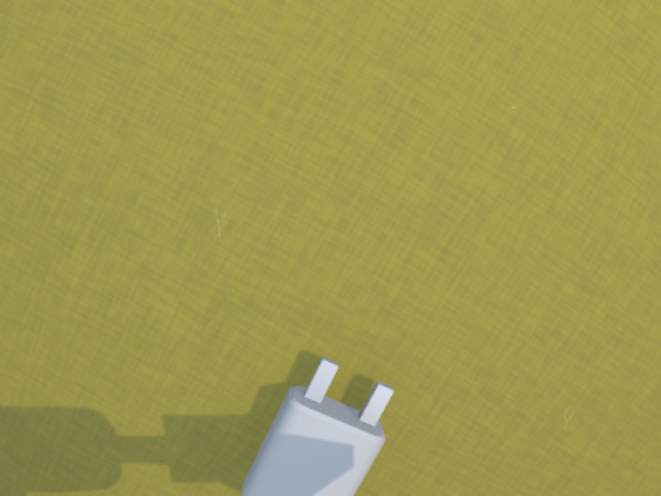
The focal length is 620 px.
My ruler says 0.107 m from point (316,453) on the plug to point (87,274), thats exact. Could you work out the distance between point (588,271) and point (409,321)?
0.072 m
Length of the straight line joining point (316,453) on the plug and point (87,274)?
0.107 m
